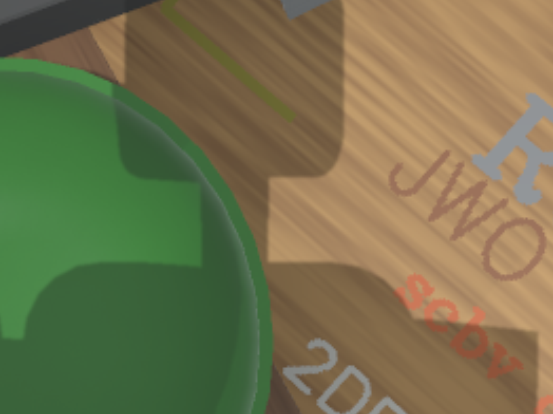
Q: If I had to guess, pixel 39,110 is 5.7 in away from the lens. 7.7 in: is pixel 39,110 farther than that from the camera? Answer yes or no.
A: Yes.
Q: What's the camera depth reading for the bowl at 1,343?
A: 11.5 in or so.
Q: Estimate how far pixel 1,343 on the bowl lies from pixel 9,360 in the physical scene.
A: ~0.2 in
